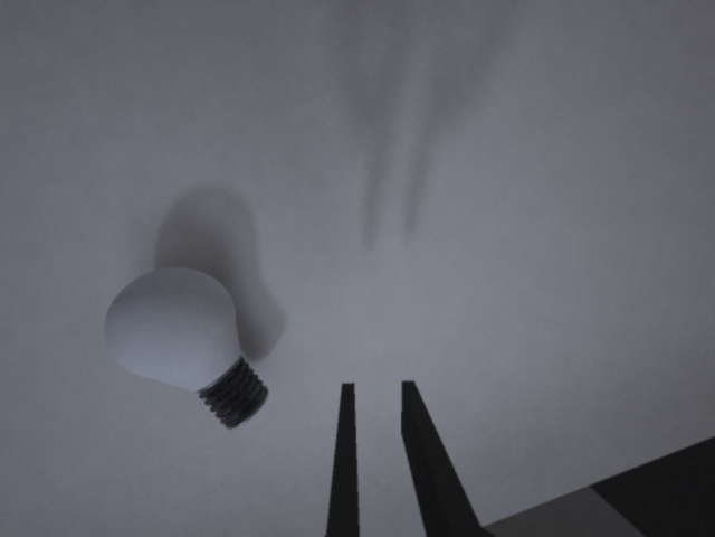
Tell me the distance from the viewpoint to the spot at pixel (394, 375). approx. 18.6 cm
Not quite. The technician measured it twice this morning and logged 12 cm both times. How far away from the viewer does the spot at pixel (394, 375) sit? 12 cm
